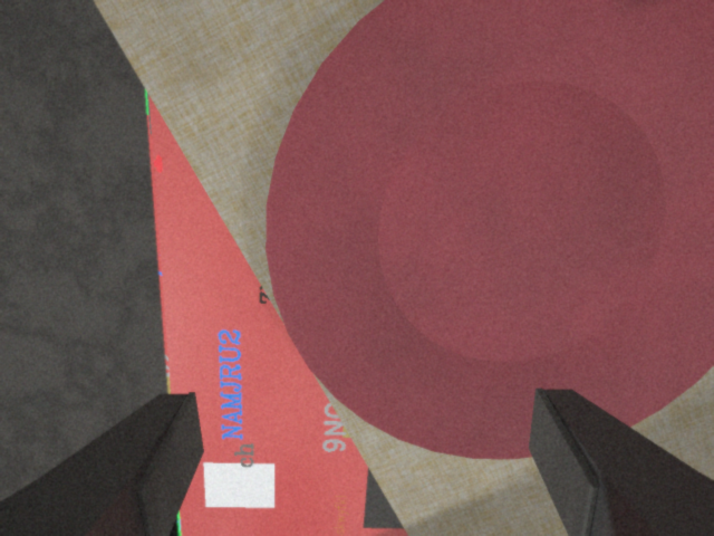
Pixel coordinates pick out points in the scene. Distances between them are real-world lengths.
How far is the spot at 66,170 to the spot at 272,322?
105.4 cm
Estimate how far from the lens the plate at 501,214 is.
23.5 cm
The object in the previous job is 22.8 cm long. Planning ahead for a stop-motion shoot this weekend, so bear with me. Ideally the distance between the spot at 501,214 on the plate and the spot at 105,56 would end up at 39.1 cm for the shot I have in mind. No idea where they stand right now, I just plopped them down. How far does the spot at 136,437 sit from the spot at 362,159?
15.2 cm
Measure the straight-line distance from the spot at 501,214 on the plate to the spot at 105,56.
105.8 cm
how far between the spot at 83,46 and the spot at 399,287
106.2 cm
